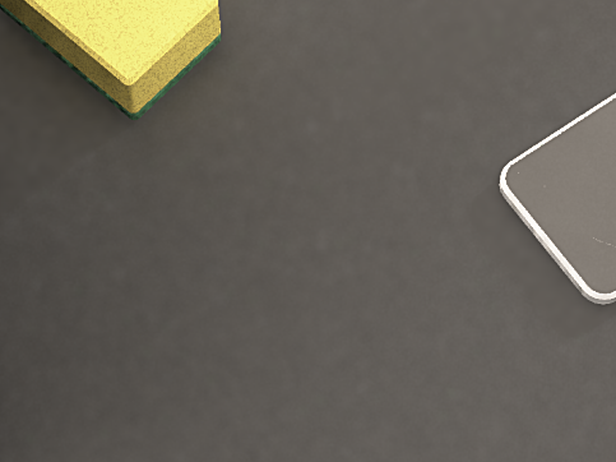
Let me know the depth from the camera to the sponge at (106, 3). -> 103.4 centimeters
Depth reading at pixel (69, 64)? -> 105.8 centimeters
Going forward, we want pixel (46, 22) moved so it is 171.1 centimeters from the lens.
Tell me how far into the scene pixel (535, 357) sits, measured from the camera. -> 100.4 centimeters
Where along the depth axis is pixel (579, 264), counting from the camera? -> 101.3 centimeters
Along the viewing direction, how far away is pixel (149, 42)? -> 102.6 centimeters
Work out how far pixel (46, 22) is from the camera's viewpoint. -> 103.7 centimeters
